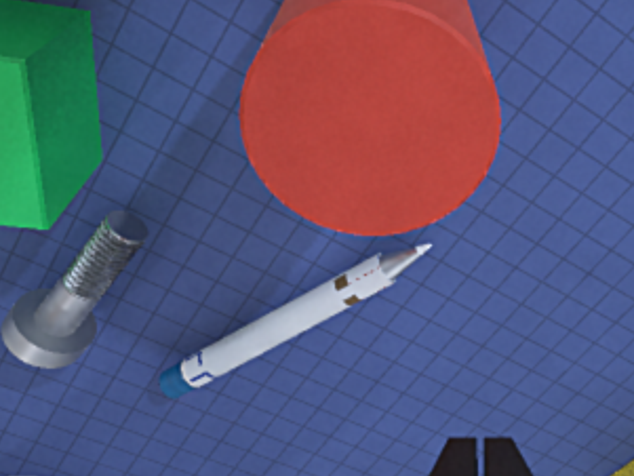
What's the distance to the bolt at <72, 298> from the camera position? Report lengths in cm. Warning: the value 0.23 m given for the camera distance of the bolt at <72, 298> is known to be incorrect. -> about 27.4 cm
